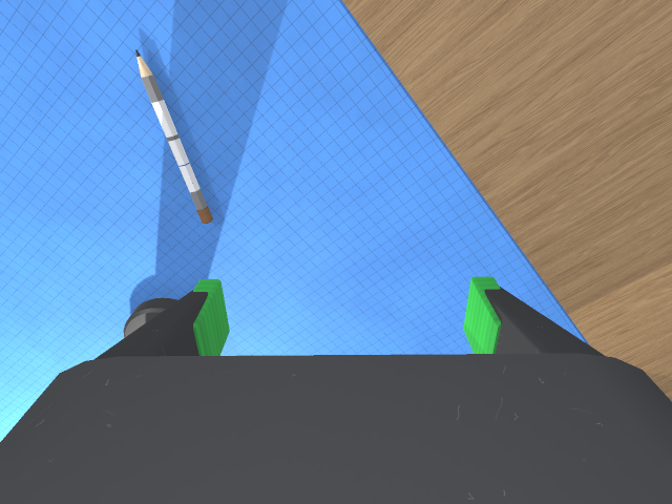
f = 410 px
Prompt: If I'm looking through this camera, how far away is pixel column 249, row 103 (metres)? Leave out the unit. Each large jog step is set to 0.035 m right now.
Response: 0.327

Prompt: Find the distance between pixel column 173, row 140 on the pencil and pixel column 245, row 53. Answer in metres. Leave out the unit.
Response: 0.091

